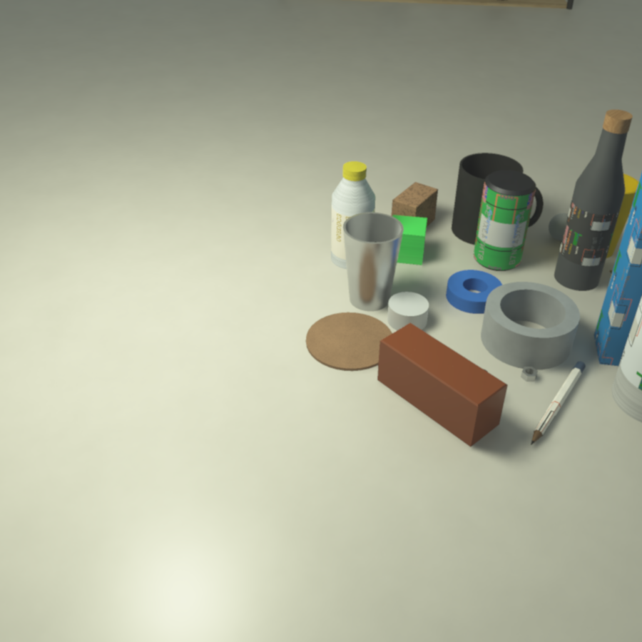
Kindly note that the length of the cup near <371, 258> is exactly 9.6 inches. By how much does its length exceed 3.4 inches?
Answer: 6.2 inches
